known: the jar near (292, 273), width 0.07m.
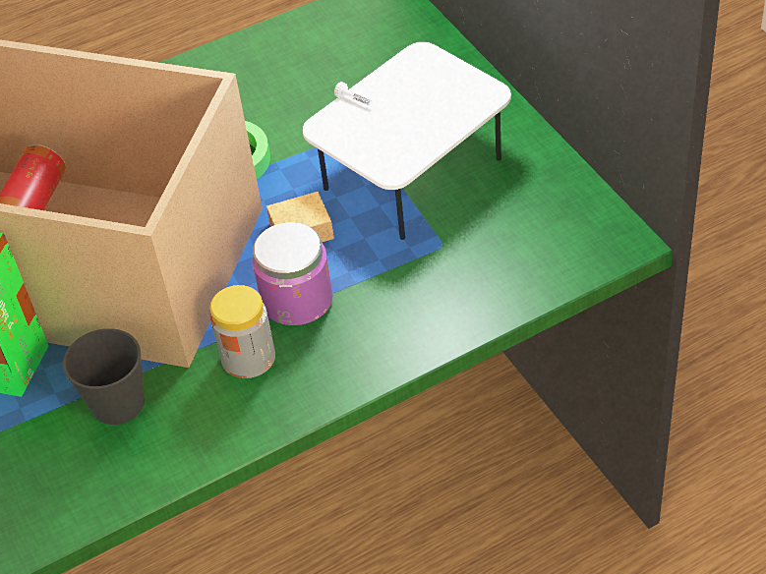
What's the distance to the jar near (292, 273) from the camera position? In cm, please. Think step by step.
True size ≈ 7.0 cm (given)
Edge pixels: (256, 279), (328, 267)
Apparent size = √((328 − 256)² + (279 − 267)²) = 73 px
Focal length ≈ 1510 px
Depth = focal length × true size ÷ apparent size = 1510 × 7.0 ÷ 73 = 144.8 cm
